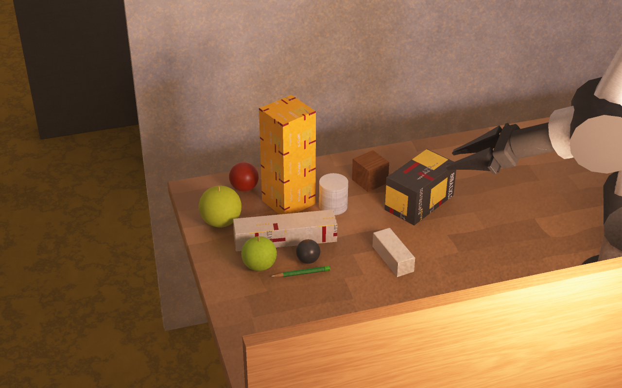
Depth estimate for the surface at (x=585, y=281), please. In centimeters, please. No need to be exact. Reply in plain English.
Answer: It's roughly 133 centimetres from the lens.
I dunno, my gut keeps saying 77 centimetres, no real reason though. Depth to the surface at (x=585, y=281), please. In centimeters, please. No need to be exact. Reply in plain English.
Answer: It's about 133 centimetres away.
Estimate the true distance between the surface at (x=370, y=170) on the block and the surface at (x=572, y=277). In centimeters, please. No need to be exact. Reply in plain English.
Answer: ~64 centimetres
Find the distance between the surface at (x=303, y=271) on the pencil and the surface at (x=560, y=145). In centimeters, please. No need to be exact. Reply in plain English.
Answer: roughly 52 centimetres
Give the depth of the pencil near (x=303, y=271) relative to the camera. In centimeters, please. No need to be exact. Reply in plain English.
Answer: It's about 173 centimetres away.
